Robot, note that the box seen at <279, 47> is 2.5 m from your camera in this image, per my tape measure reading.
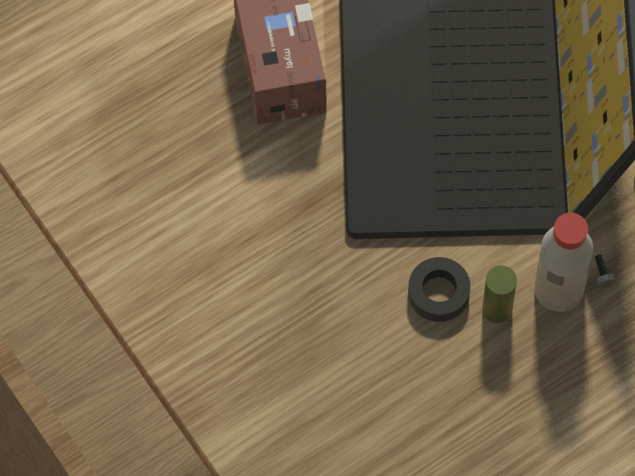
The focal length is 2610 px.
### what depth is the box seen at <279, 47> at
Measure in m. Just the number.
2.5

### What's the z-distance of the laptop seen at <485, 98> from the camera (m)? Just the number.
2.54

